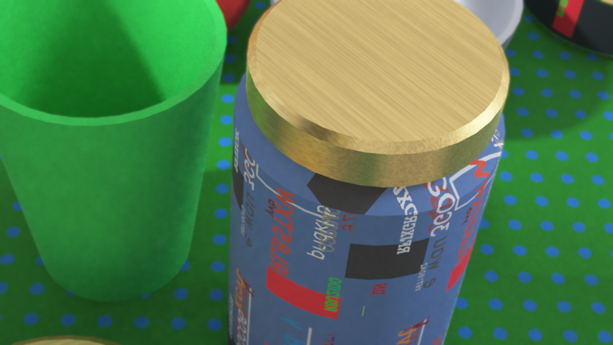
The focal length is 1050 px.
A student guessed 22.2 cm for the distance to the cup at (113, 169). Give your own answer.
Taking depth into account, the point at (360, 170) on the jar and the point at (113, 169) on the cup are 8.9 cm apart.
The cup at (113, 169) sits 29.6 cm from the camera.
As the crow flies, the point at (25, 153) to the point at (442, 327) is 12.9 cm.
